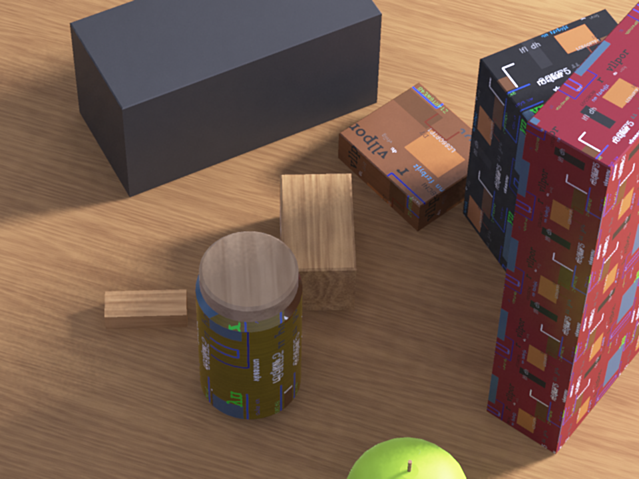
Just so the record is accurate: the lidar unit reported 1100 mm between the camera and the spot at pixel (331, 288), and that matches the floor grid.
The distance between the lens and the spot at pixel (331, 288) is 1100 mm.
